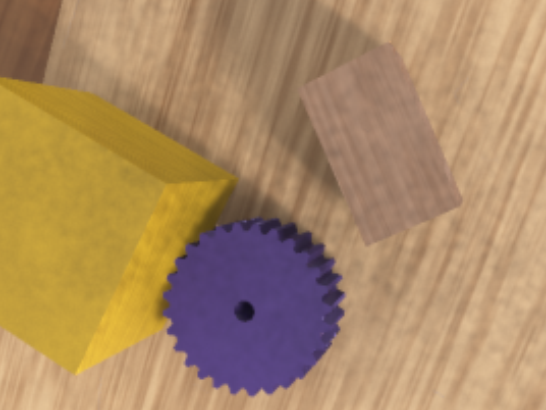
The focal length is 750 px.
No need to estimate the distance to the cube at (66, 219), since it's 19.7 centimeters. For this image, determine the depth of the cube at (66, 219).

19.7 centimeters.

